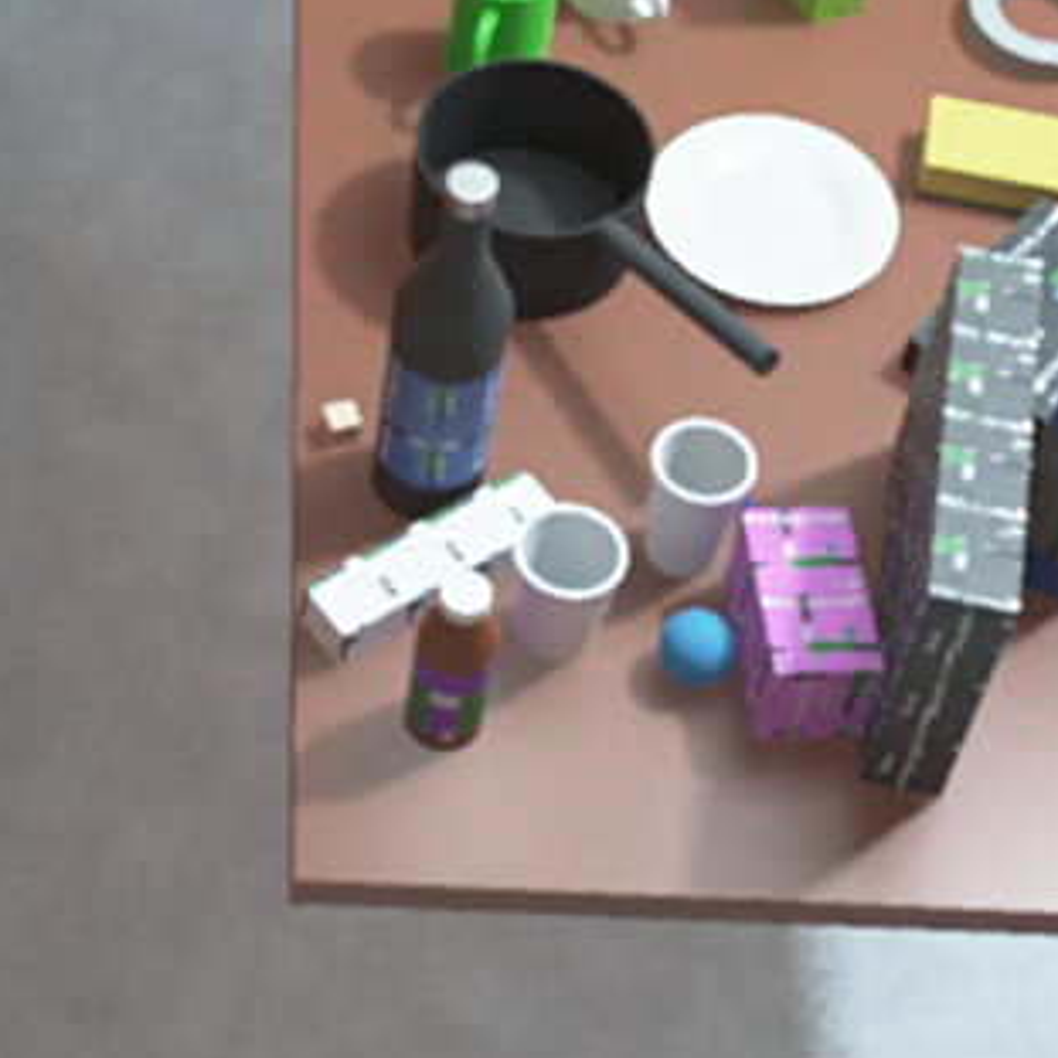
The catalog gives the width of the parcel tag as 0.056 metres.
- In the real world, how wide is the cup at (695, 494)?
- approximately 0.06 metres
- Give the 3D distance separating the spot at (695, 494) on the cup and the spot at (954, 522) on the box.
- approximately 0.26 metres
